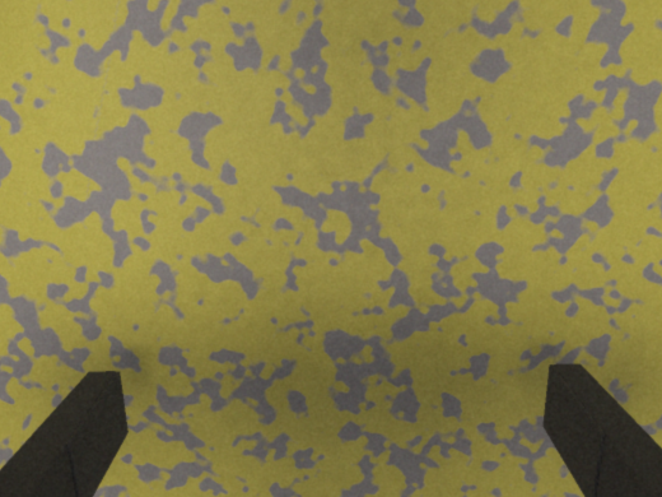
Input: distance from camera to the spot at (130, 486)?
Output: 0.151 meters.
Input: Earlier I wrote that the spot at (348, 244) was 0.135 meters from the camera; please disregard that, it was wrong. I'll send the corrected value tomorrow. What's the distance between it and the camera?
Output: 0.13 meters.
